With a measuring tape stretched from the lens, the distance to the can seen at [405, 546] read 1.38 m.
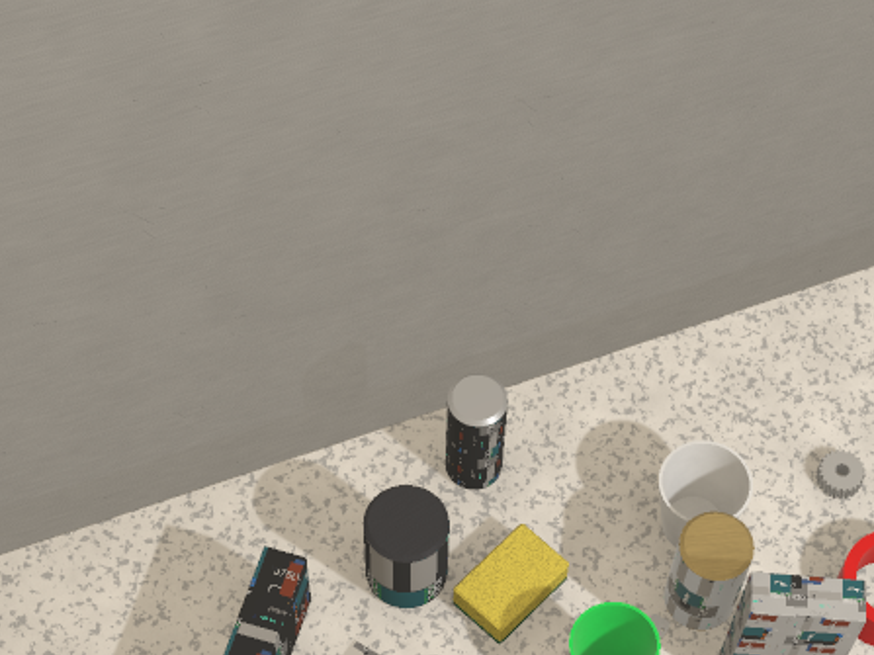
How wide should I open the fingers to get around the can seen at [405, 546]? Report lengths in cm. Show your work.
Depth ≈ 138.0 cm (as stated)
Opposite edges: (364, 546), (446, 546)
Apparent span = 446 − 364 = 82 px
Focal length ≈ 1990 px
True span = depth × apparent span / focal length = 138.0 × 82 / 1990 = 5.7 cm
